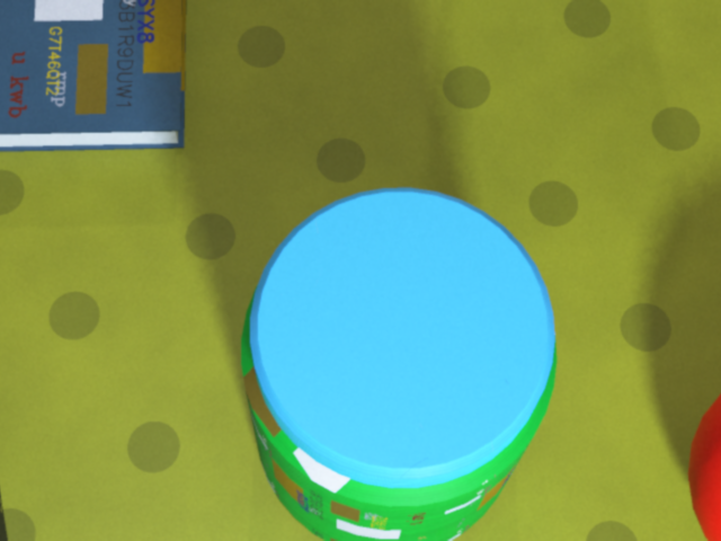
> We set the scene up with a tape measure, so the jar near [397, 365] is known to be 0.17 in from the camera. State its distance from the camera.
I think there's been a mix-up: it looks like 13 in, not 0.17 in.
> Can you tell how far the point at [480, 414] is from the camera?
approx. 13 in
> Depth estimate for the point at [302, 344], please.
approx. 14 in
